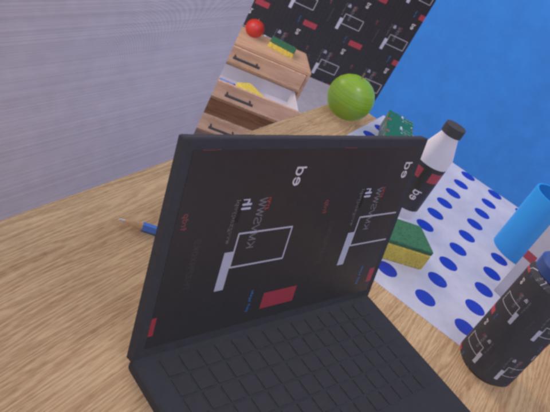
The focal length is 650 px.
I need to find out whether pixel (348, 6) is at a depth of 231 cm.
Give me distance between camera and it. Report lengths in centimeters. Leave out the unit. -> 370
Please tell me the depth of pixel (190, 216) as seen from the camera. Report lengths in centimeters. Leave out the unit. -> 48
